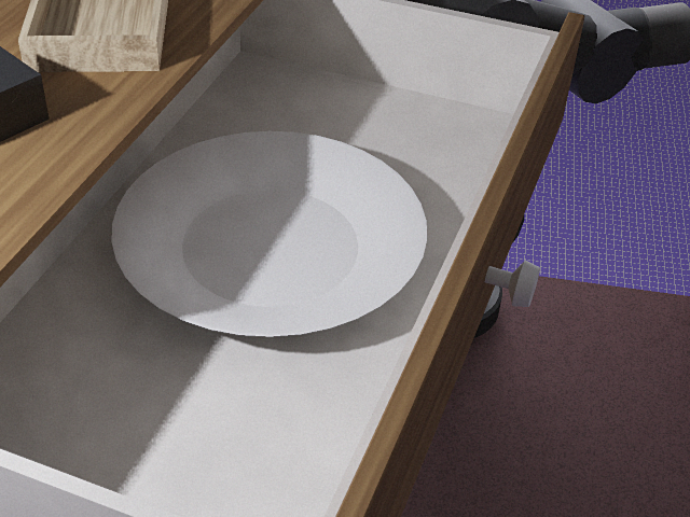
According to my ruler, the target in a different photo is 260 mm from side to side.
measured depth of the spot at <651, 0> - 3548 mm
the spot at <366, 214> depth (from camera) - 709 mm
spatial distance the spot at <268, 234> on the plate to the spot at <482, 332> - 578 mm
